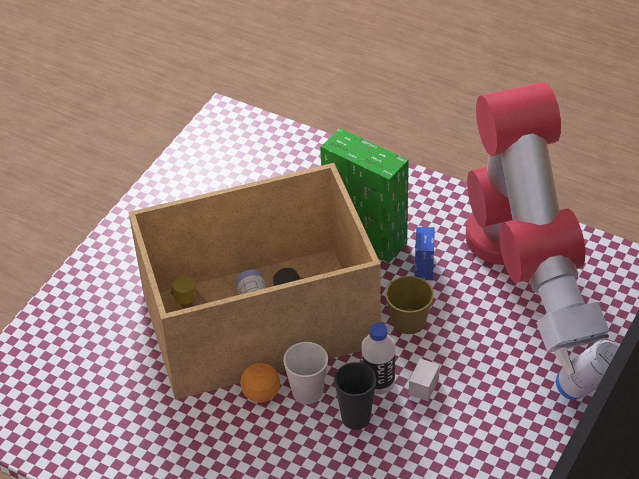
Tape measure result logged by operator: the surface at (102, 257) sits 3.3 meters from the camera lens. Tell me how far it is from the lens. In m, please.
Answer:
3.3
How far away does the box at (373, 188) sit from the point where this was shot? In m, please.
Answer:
3.12
